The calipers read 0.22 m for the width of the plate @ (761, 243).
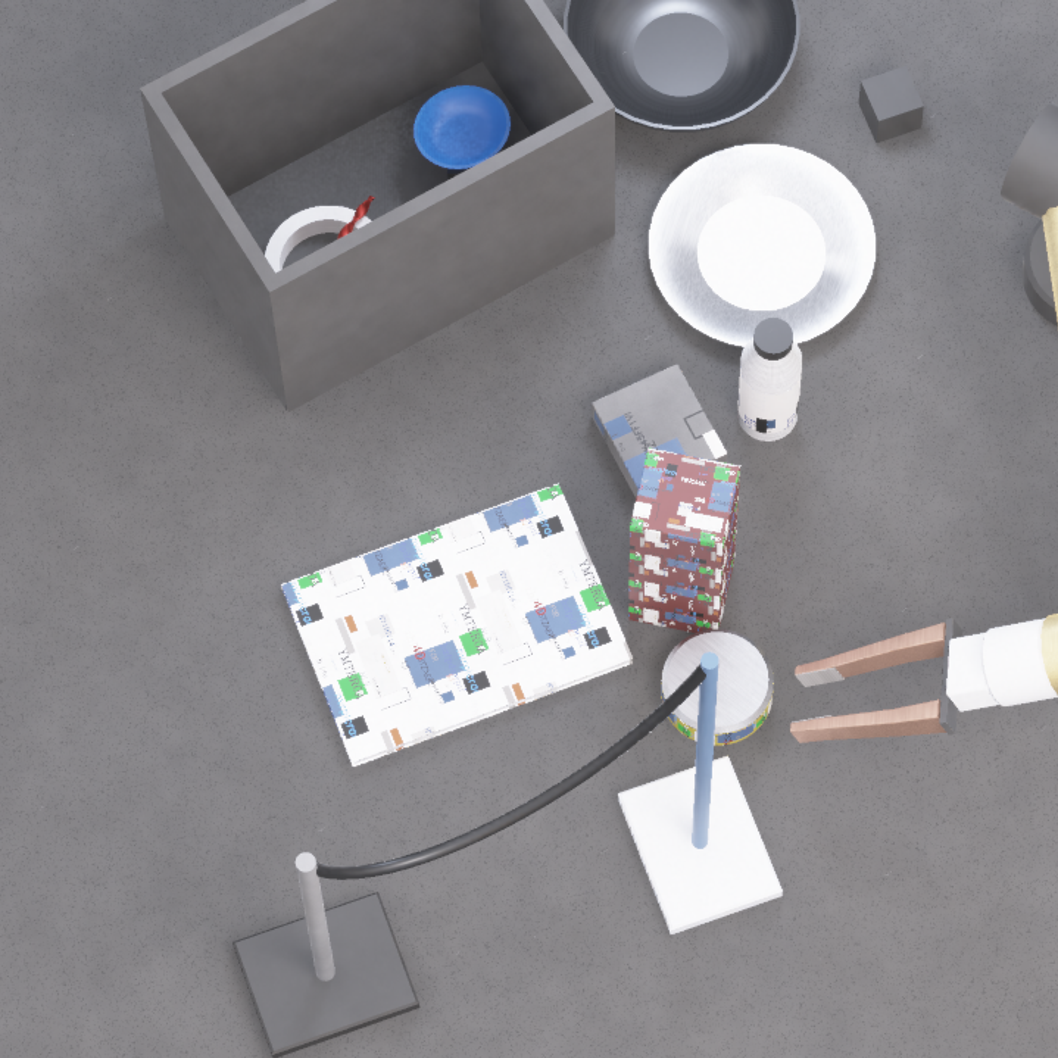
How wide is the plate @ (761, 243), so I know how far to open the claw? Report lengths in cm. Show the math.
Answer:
Physical size = 22.0 cm (given)
Answer: 22.0 cm
